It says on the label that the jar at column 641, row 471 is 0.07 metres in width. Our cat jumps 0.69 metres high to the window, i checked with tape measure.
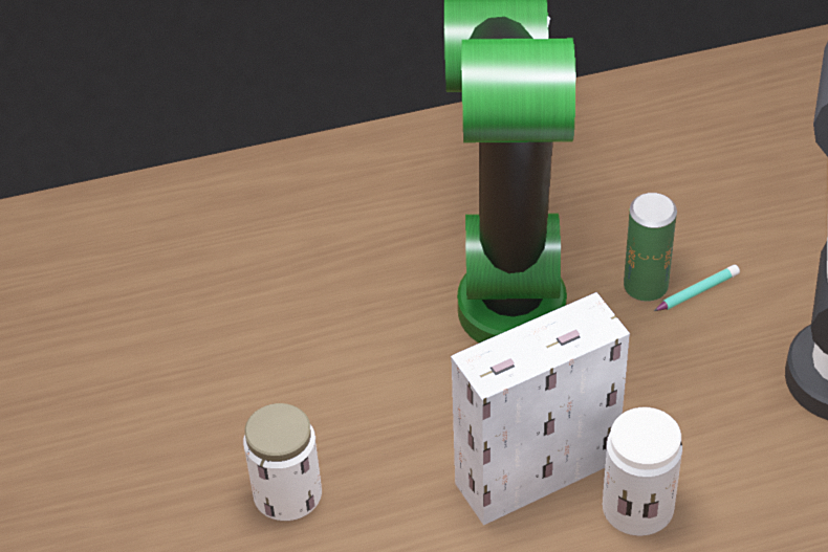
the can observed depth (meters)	1.92
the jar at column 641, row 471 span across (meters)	0.07
